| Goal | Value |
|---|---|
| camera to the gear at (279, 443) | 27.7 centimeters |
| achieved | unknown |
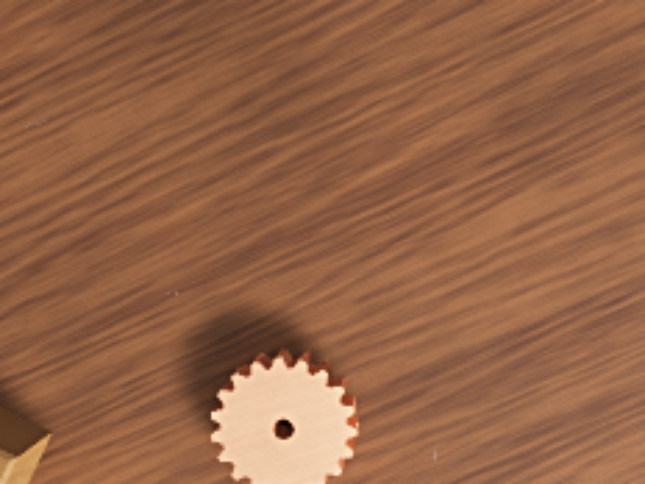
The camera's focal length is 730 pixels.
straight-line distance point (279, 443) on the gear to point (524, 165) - 10.7 centimeters.
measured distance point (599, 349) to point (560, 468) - 3.9 centimeters.
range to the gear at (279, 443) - 20.9 centimeters.
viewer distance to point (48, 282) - 22.4 centimeters.
